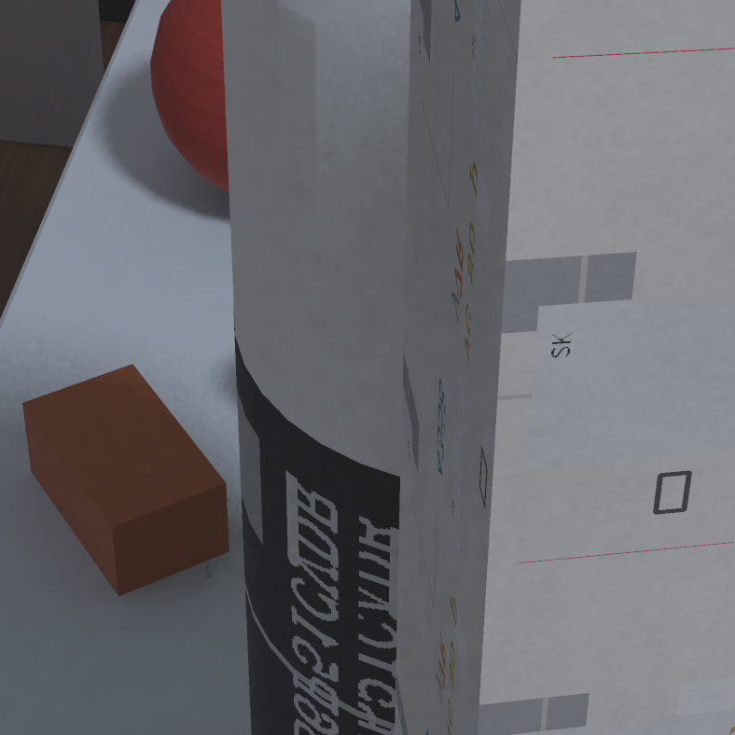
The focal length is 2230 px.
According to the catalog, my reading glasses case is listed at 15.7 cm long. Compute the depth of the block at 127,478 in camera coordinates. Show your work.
Physical span ≈ 5.5 cm
Endpoints: (65, 387), (191, 566)
Span in the image = √((191 − 65)² + (566 − 387)²) = 219 px
Distance from the camera = focal length × physical span ÷ span in the image = 2230 × 5.5 ÷ 219 = 56.0 cm
